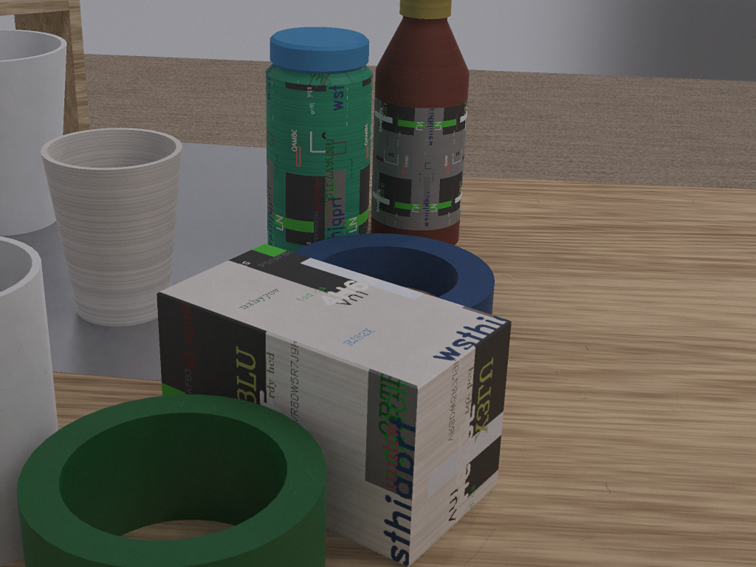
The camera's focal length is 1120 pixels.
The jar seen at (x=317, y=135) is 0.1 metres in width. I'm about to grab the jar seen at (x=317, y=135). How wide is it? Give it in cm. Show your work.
Physical span = 10.0 cm (as stated)
There's nothing to calculate: the width is 10.0 cm.
